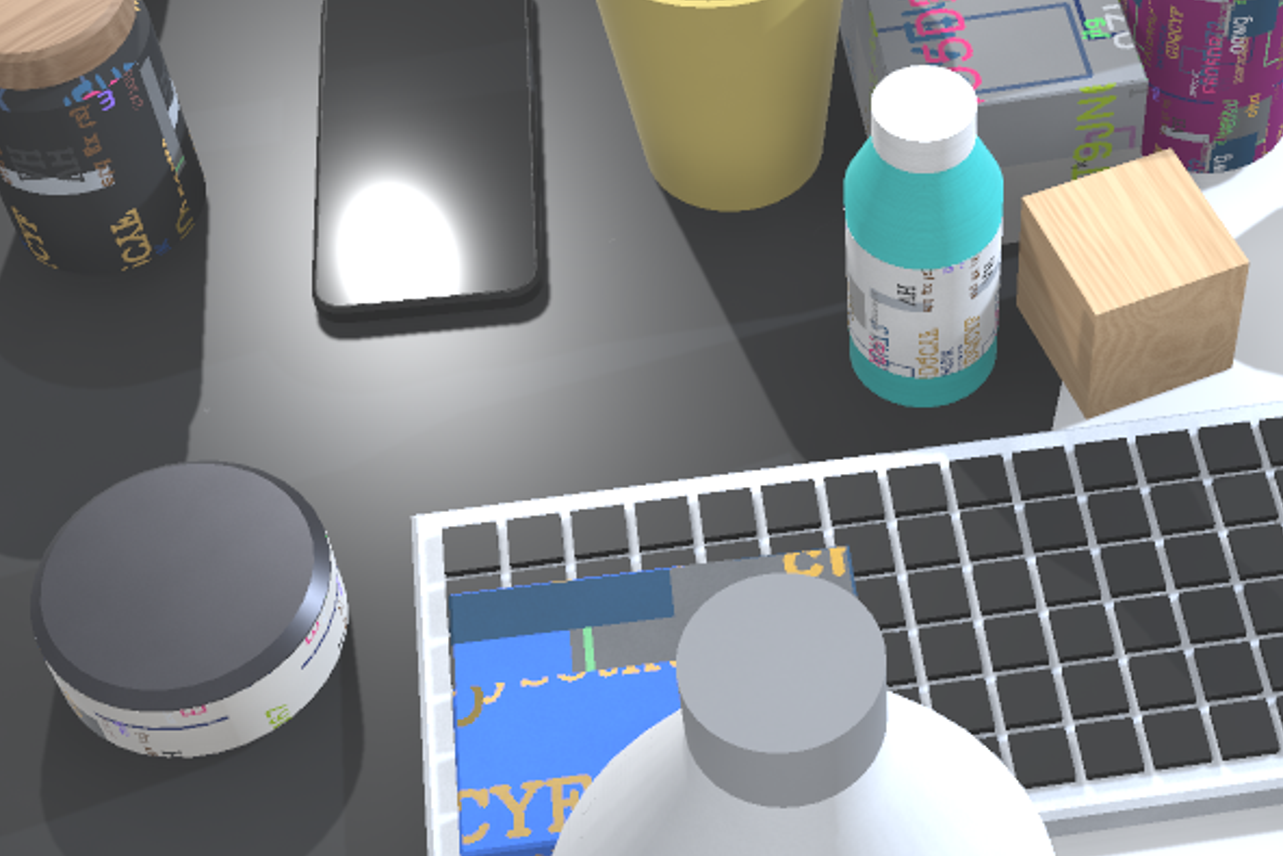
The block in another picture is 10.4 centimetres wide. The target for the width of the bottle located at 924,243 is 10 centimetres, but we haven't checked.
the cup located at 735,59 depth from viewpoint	74.7 centimetres.
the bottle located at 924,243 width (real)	4.5 centimetres.
